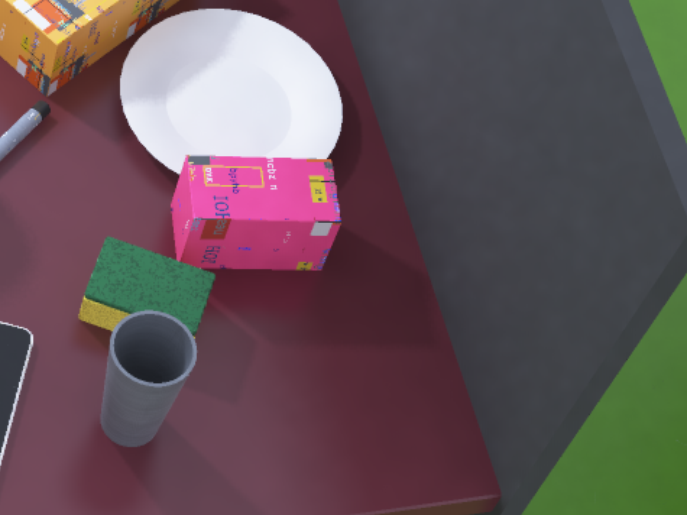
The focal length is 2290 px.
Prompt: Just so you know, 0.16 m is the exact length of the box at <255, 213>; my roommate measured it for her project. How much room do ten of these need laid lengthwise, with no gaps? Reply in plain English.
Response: That would be 1.6 m.

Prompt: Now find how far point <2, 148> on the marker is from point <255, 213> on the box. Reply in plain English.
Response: I get 0.26 m.

